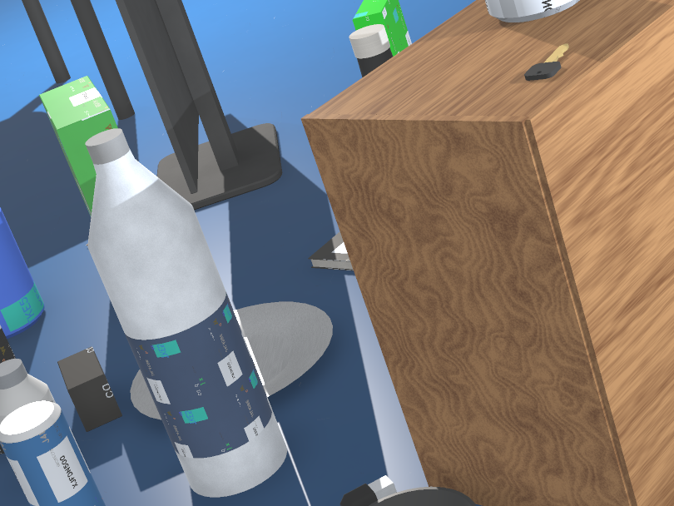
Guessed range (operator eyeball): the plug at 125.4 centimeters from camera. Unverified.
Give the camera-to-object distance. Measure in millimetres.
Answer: 1088
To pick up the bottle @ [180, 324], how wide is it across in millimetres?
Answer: 87
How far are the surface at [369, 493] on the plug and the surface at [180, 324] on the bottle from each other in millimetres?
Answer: 195
